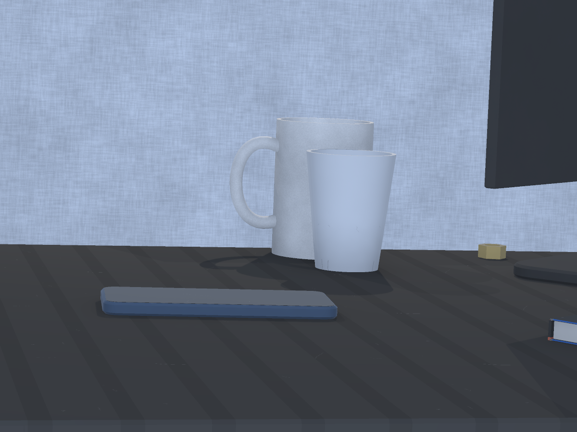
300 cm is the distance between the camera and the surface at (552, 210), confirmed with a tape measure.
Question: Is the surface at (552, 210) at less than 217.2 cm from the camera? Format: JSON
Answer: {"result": false}

